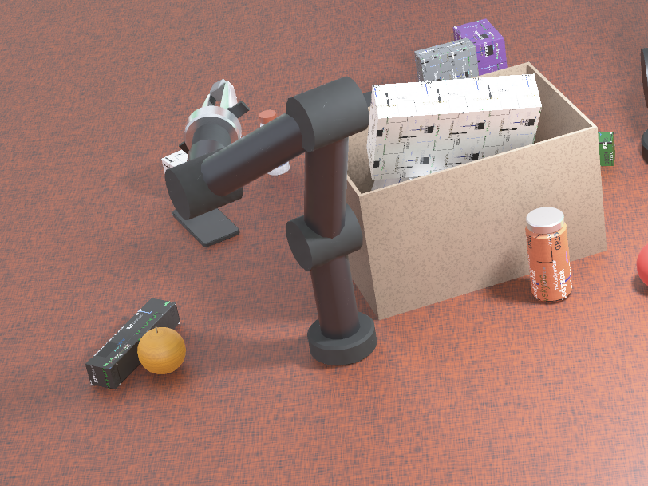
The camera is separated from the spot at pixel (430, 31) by 11 feet.
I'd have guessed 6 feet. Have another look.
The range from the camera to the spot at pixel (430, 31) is 11 feet.
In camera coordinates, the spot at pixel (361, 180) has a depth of 9 feet.
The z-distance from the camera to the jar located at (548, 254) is 8 feet.
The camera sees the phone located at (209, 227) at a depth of 10 feet.
